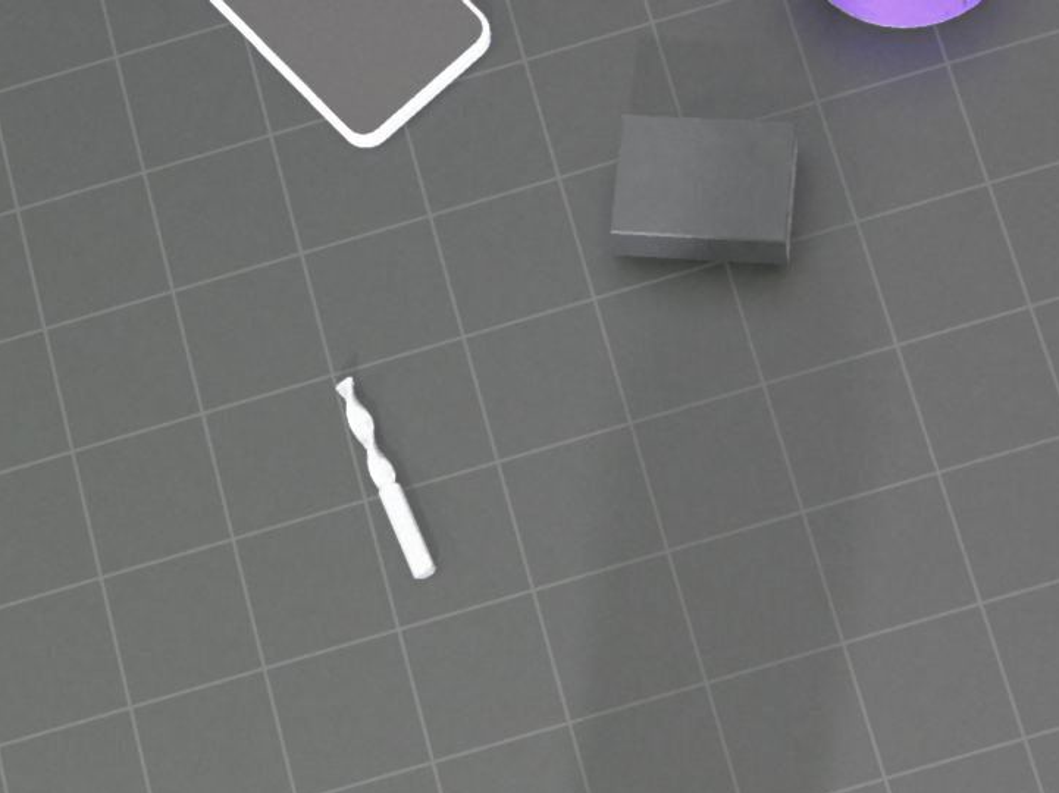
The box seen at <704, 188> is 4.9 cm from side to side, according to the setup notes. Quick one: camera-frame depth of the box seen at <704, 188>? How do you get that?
True size ≈ 4.9 cm (given)
Opposite edges: (615, 183), (791, 193)
Size in pixels = √((791 − 615)² + (193 − 183)²) = 176 px
Focal length ≈ 2550 px
Distance from the camera = focal length × true size / size in pixels = 2550 × 4.9 / 176 = 71.0 cm
